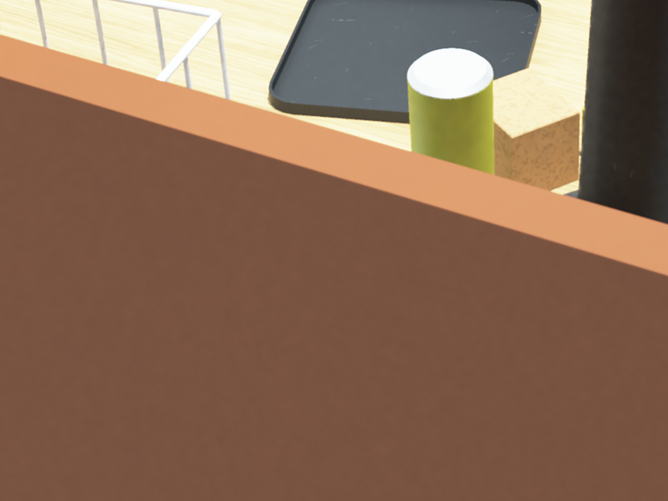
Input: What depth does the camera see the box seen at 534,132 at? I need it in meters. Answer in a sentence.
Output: It's 1.198 m away.
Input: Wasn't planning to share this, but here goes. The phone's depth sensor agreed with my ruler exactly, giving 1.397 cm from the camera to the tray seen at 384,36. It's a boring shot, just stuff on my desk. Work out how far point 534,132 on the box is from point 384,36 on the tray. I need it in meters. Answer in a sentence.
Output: That's roughly 0.236 m.
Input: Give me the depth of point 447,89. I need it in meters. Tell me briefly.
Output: Approximately 1.102 m.
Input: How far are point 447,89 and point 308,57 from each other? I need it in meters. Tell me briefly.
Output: Close to 0.296 m.
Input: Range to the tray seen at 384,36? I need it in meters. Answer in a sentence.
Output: Roughly 1.397 m. The 1.397 cm figure must have the wrong number or unit.
